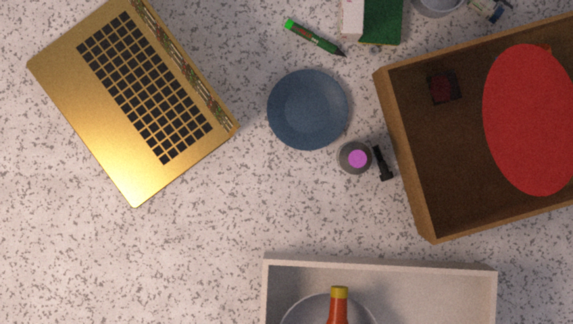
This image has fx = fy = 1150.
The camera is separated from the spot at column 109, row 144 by 2.06 m.
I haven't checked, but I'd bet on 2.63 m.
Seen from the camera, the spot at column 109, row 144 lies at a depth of 2.06 m.
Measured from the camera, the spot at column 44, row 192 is 2.07 m away.
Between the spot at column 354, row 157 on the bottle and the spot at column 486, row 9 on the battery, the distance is 0.38 m.
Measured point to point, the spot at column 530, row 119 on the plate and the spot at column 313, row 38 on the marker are 0.42 m apart.
